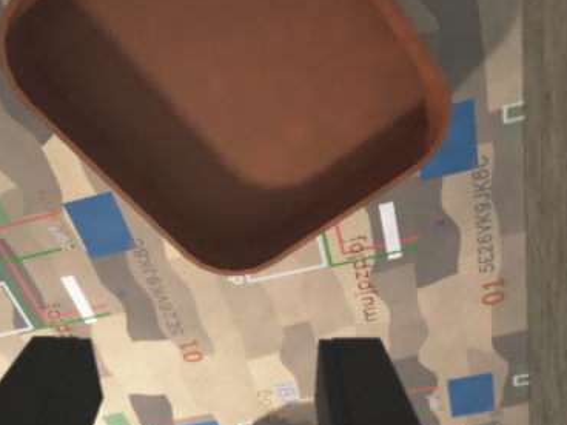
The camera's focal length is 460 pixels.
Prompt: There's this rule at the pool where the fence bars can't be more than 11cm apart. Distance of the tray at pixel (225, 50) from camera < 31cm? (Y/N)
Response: Y.

